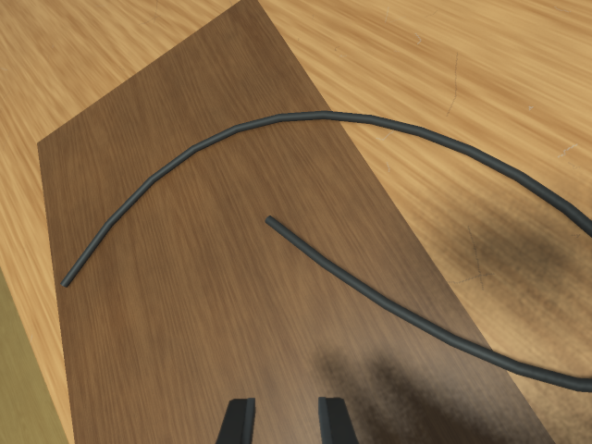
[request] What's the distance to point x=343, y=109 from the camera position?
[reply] It's about 23.8 centimeters away.
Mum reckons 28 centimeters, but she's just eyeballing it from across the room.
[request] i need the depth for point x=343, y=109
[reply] Roughly 23.8 centimeters from the viewpoint.
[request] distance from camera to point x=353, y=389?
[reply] Depth: 18 centimeters.
